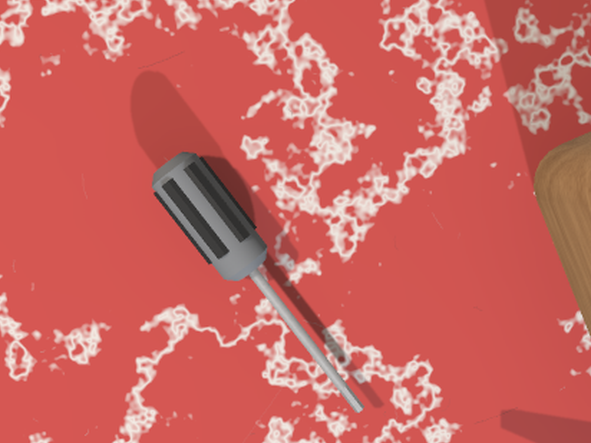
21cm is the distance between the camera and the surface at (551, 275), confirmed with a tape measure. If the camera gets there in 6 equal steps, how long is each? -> 3.5cm
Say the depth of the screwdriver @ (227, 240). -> 18.8cm
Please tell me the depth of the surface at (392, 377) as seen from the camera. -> 21cm
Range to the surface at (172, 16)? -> 19.7cm
